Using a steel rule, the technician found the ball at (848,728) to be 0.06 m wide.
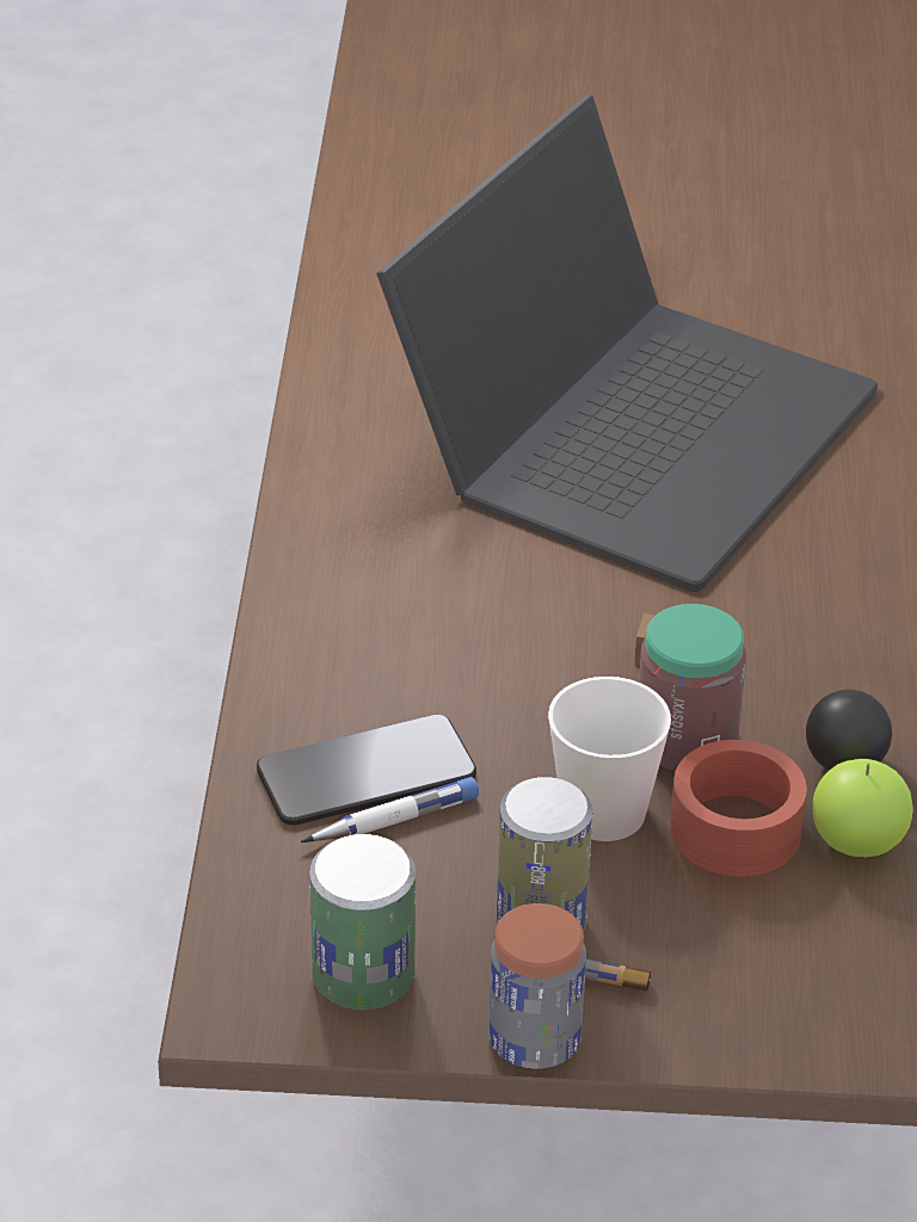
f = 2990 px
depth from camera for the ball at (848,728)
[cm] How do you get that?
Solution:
Real size = 6.0 cm, as given
Opposite edges: (807, 734), (890, 721)
Size in the image = √((890 − 807)² + (734 − 721)²) = 84 px
Depth = focal length × real size / size in the image = 2990 × 6.0 / 84 = 213.6 cm
